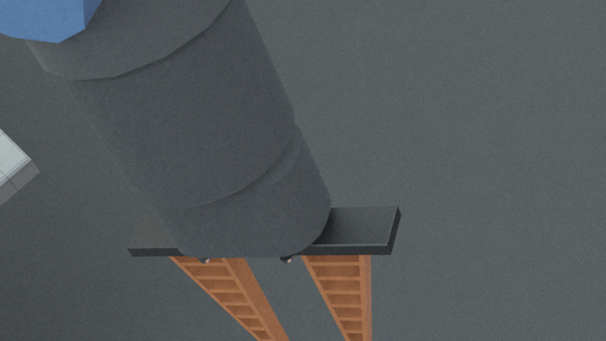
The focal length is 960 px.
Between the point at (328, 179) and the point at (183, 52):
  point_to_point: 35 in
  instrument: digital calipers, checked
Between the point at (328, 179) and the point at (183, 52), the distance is 35 in.
